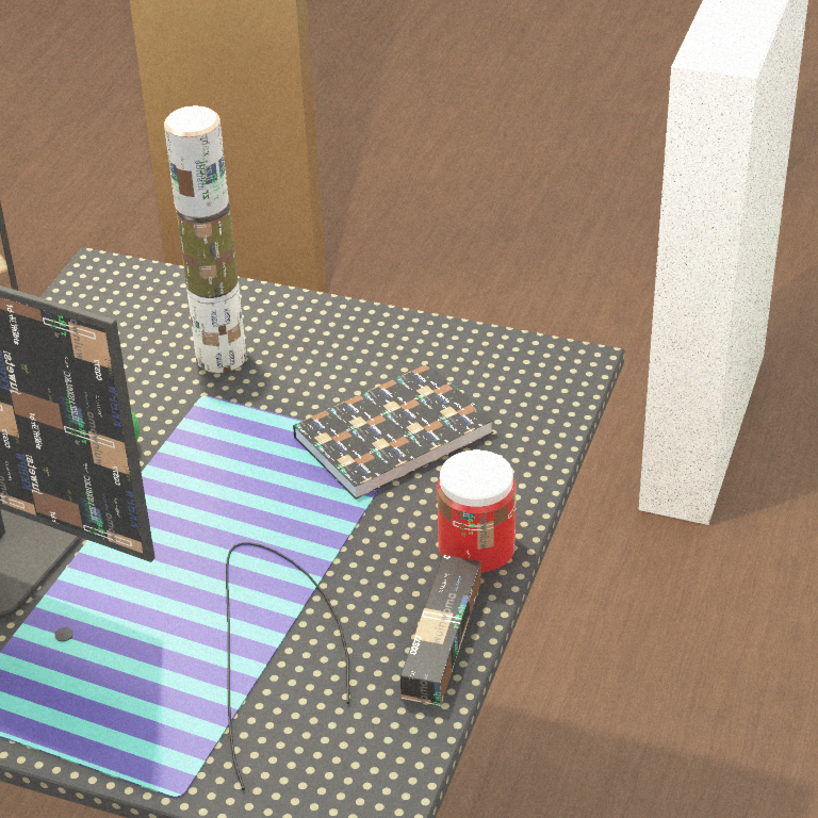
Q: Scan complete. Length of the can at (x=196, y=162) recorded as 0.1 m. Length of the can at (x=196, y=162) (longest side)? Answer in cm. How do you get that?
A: Physical size ≈ 10.0 cm (your figure)
There's nothing to calculate: the length is 10.0 cm.
